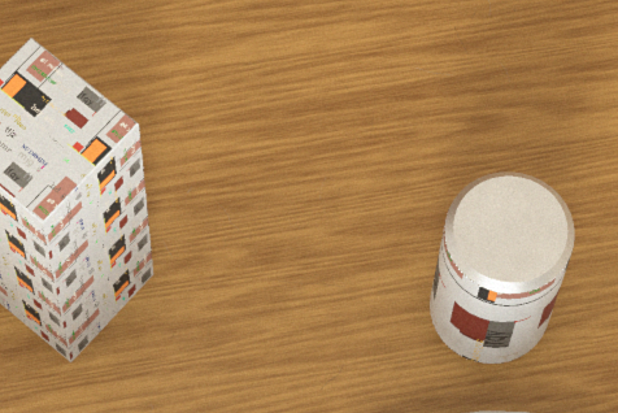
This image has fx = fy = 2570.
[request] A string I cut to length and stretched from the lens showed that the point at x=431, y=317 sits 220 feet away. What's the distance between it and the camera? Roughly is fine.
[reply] It looks closer to 5 feet, so I'd double-check that 220 feet.
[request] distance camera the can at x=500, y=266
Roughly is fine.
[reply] Approximately 4 feet.
